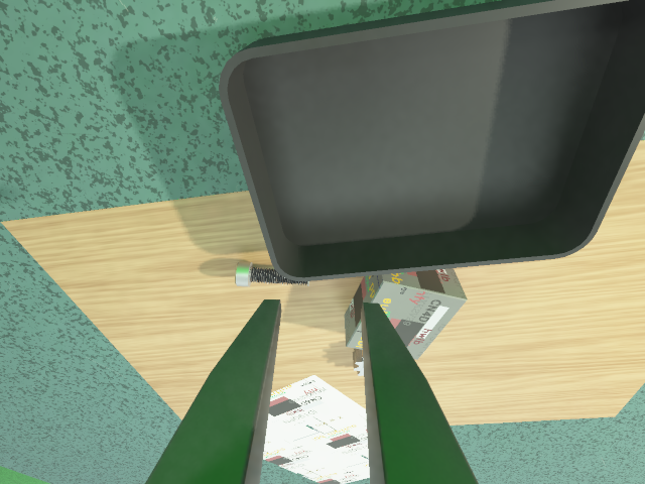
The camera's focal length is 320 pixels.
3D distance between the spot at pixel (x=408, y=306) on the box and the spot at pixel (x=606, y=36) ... 175 mm
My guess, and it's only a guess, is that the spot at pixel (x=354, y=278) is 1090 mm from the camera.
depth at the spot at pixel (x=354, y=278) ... 254 mm
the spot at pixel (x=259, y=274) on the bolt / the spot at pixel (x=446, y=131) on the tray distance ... 154 mm
